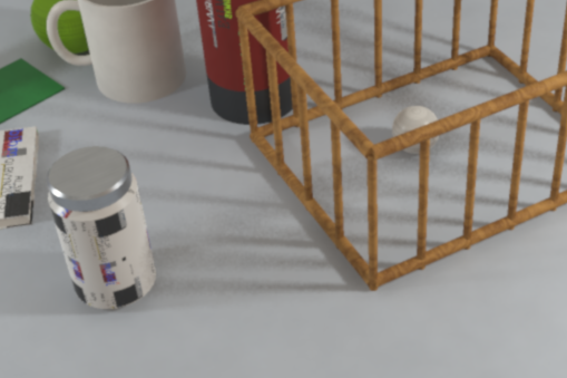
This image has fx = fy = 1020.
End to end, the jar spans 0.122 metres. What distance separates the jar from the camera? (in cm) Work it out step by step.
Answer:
True span = 12.2 cm (your figure)
Opposite edges: (81, 149), (121, 307)
Apparent span = √((121 − 81)² + (307 − 149)²) = 163 px
Distance = focal length × true span ÷ apparent span = 1020 × 12.2 ÷ 163 = 76.3 cm
